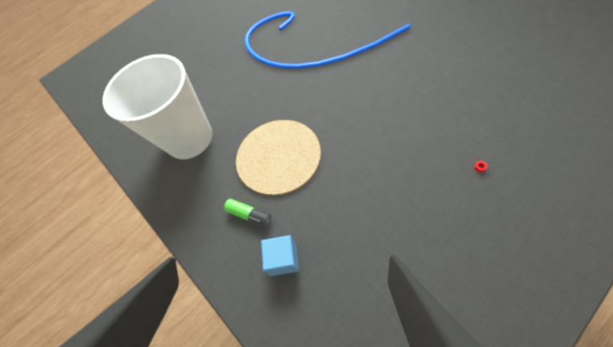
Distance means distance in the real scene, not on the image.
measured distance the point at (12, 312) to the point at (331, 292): 169.9 cm
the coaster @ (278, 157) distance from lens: 34.8 cm
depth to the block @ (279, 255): 27 cm
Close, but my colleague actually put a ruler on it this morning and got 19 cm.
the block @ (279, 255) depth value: 19 cm
